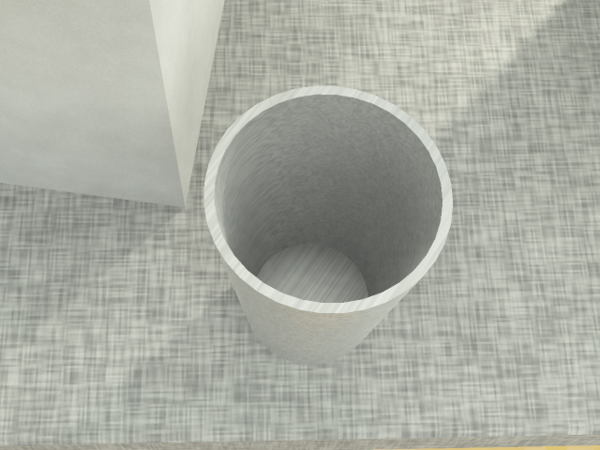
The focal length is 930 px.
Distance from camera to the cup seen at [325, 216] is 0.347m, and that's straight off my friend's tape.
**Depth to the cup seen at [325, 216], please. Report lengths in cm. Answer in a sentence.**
The z-distance from the camera to the cup seen at [325, 216] is 34.7 centimeters.

